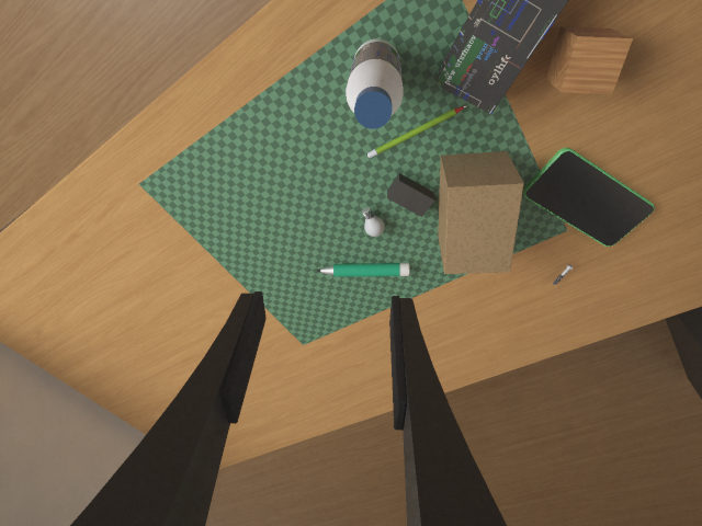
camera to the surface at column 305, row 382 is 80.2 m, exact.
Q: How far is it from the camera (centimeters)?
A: I think there's been a mix-up: it looks like 80.2cm, not 80.2 m.
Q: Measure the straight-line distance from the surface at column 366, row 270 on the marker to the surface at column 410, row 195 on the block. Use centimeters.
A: approx. 13.1cm
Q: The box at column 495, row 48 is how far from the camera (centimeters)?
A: approx. 40.2cm
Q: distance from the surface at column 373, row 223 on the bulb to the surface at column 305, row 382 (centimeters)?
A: approx. 37.6cm
